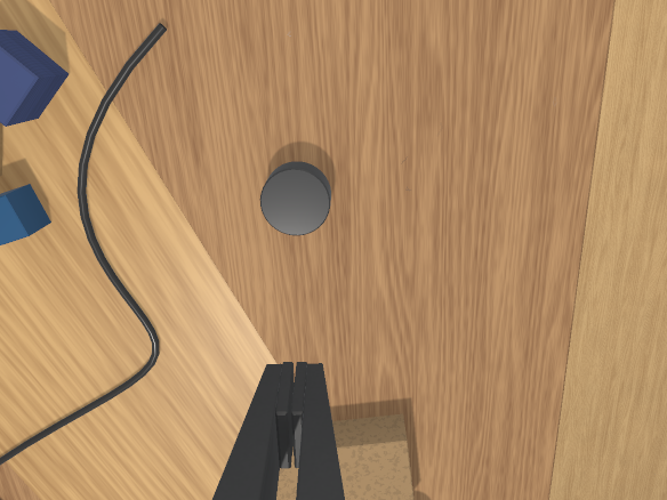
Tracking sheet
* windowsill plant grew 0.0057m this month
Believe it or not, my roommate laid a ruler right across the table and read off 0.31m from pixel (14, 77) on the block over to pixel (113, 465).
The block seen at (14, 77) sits 0.289m from the camera.
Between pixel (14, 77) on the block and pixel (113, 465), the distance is 0.31m.
